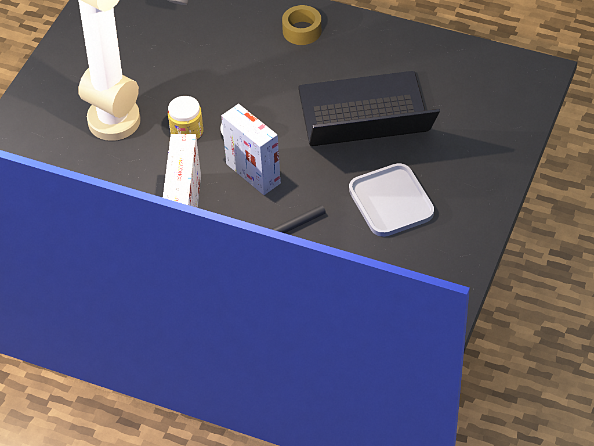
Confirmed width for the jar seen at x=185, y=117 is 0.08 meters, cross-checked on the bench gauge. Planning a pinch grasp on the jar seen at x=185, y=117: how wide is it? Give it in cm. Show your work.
Physical size = 8.0 cm (your figure)
Answer: 8.0 cm
